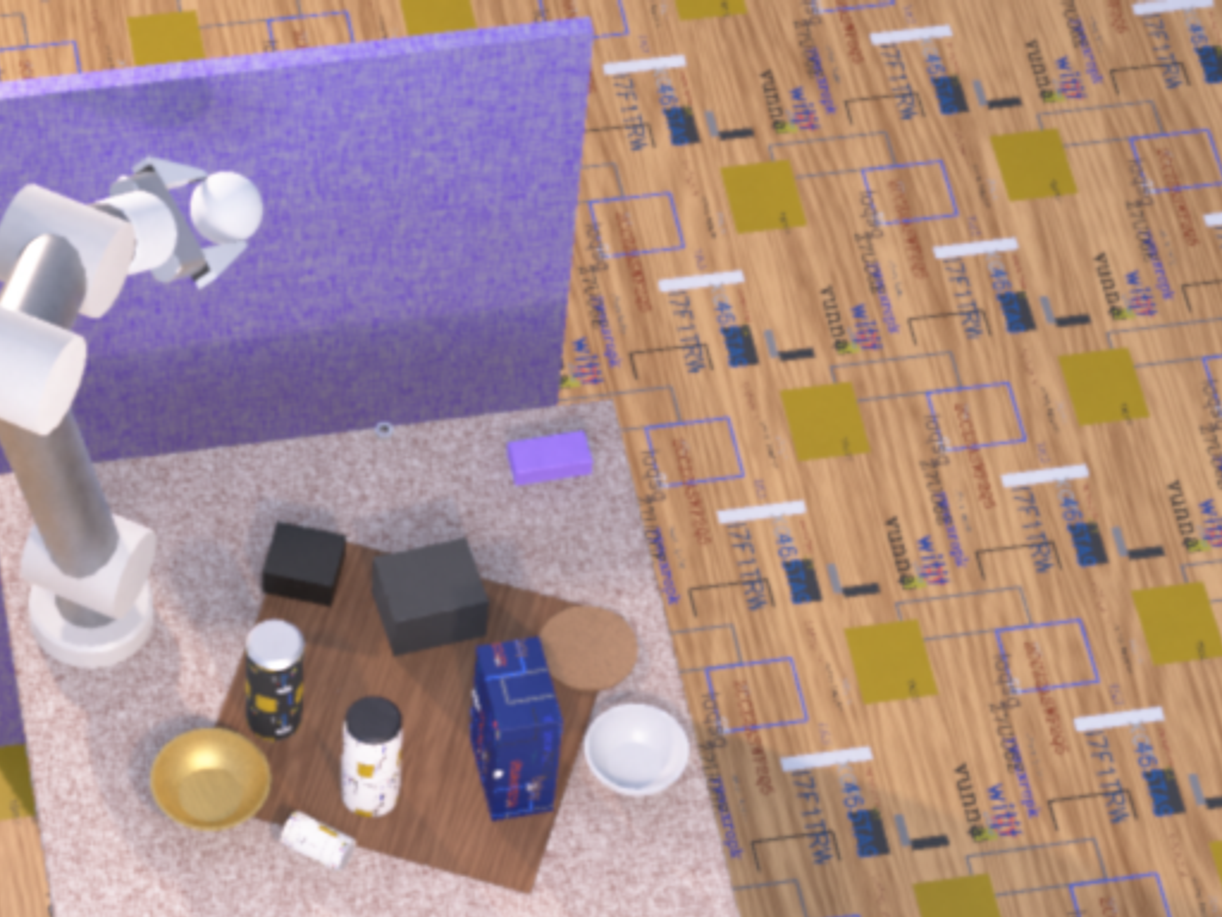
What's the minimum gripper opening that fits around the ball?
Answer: Approximately 6 centimeters.
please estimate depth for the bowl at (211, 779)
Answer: Approximately 438 centimeters.
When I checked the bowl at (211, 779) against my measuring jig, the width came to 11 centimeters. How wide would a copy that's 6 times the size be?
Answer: 66 centimeters.
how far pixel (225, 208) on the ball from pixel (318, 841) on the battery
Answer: Approximately 60 centimeters.
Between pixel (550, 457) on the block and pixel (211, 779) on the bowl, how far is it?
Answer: Approximately 49 centimeters.
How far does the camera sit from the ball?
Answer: Approximately 442 centimeters.
